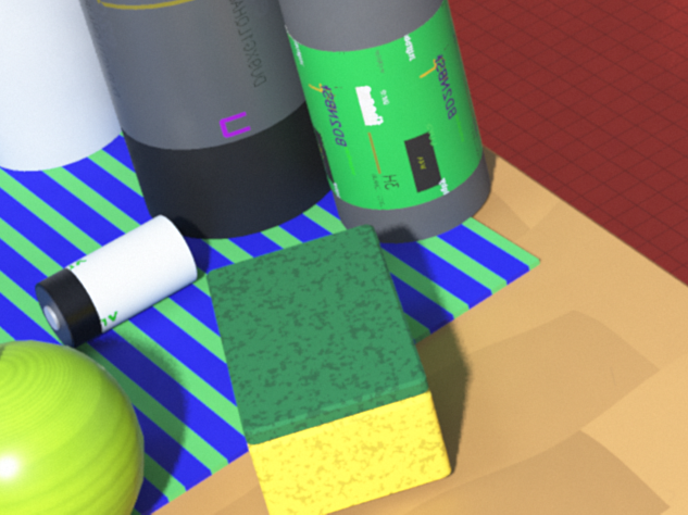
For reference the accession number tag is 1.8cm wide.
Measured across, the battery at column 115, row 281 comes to 2.5cm.
